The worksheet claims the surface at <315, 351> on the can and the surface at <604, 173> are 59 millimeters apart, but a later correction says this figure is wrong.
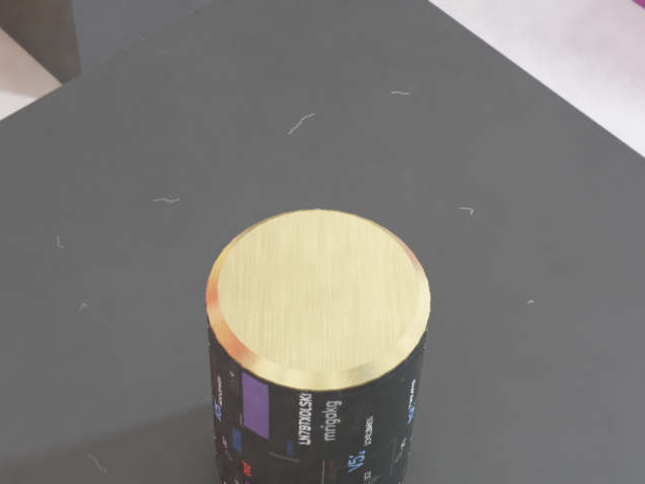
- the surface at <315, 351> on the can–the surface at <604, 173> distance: 247 millimeters
